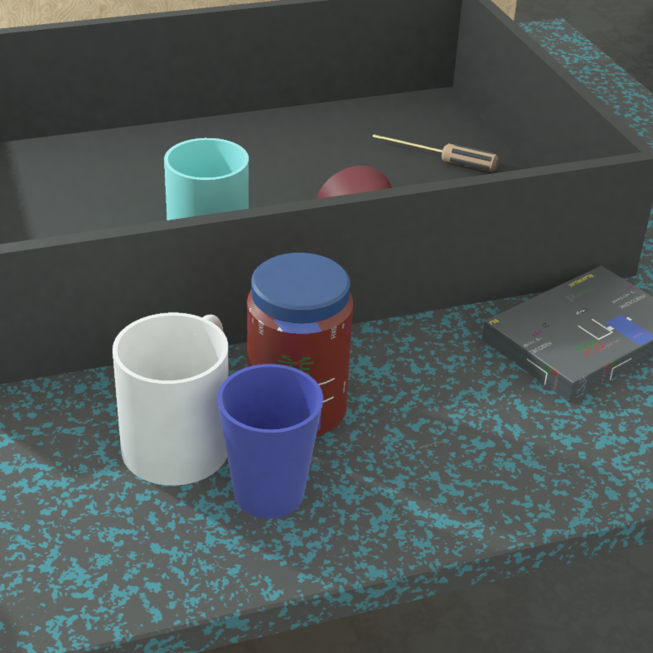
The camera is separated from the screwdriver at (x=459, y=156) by 1238 mm.
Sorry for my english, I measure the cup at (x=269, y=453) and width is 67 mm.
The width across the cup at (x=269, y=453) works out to 67 mm.
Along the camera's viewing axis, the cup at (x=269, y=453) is 885 mm out.
